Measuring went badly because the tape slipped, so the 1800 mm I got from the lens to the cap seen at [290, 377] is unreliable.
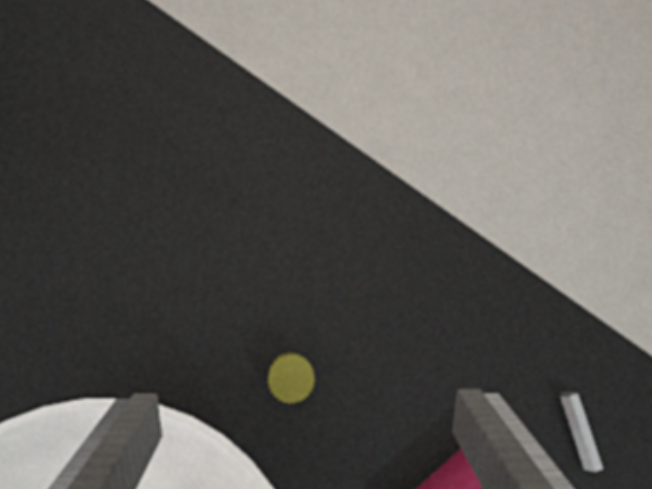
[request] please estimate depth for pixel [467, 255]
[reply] ~213 mm
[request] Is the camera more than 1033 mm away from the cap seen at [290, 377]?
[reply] Nope
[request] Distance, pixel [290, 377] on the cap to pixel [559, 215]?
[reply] ~1274 mm
